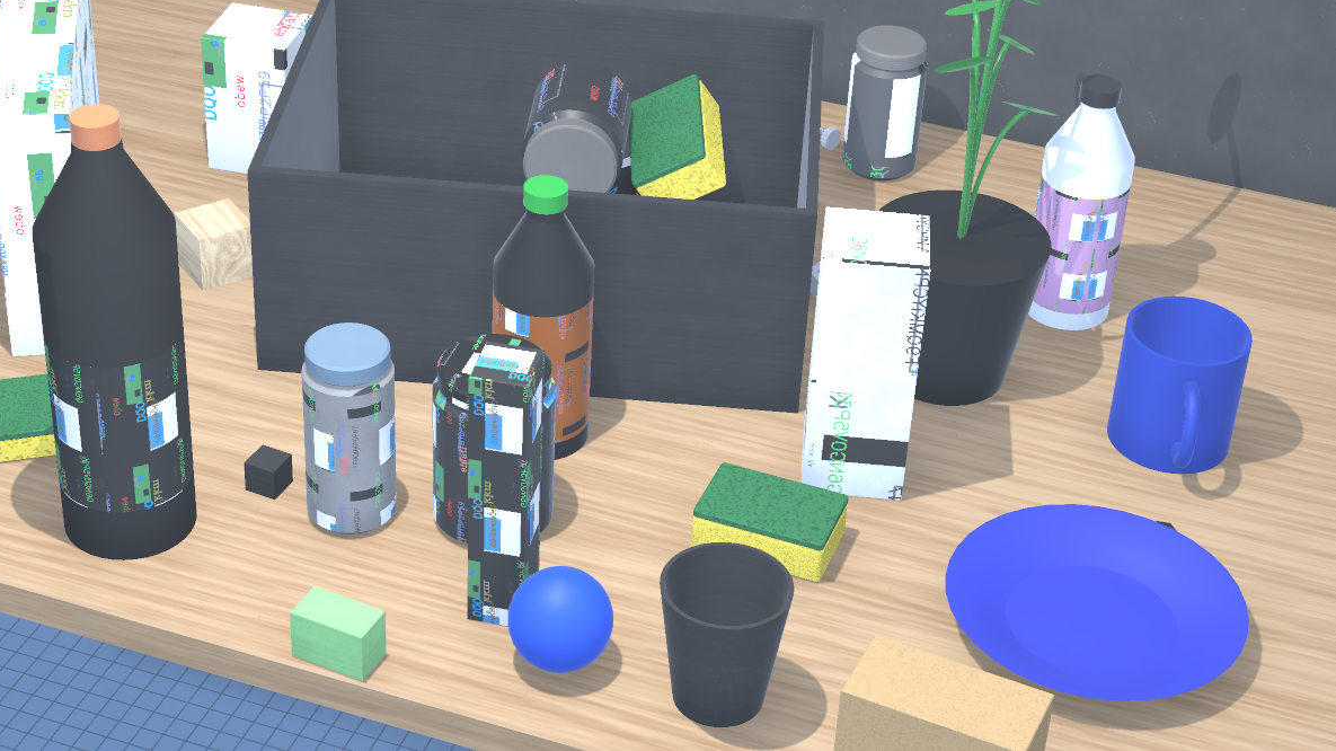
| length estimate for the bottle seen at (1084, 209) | 0.21 m |
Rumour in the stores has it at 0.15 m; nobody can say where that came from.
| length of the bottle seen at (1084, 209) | 0.21 m |
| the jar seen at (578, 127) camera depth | 1.83 m |
